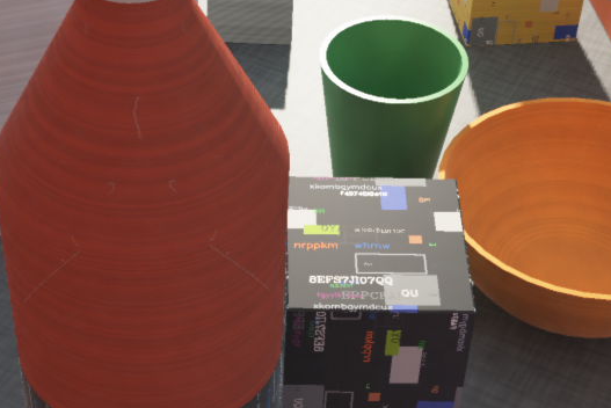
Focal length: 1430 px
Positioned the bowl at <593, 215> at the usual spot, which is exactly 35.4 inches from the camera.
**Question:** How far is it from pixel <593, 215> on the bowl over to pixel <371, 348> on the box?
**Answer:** 12 inches.

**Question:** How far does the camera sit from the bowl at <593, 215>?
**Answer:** 35.4 inches.

